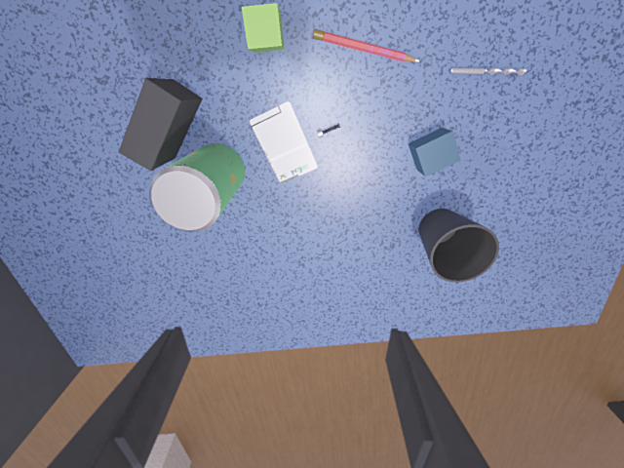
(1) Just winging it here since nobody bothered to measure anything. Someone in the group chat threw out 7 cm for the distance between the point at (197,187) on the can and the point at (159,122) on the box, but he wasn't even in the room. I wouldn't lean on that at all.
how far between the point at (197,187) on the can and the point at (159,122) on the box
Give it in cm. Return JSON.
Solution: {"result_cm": 9.1}
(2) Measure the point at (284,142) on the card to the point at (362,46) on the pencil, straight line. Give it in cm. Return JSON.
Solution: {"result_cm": 13.5}
